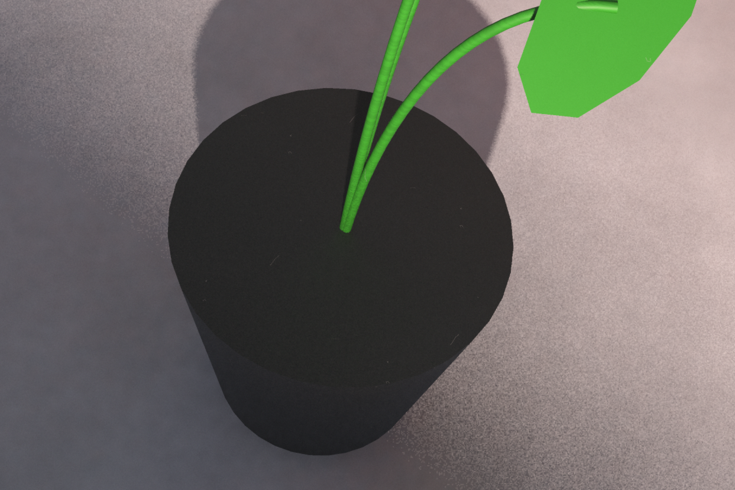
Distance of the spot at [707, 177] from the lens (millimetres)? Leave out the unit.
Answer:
749
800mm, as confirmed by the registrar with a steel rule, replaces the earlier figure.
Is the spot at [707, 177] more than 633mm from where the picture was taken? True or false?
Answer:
true
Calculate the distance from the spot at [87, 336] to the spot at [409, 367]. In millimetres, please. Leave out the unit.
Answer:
217
